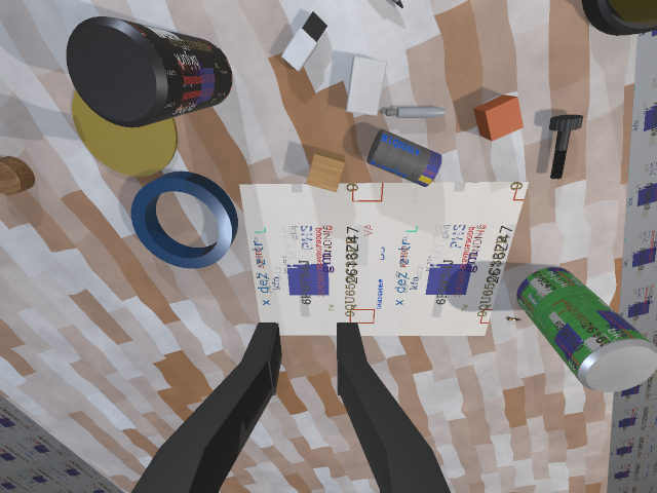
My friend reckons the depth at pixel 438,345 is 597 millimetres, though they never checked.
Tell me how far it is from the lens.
440 millimetres.
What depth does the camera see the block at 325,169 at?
298 millimetres.
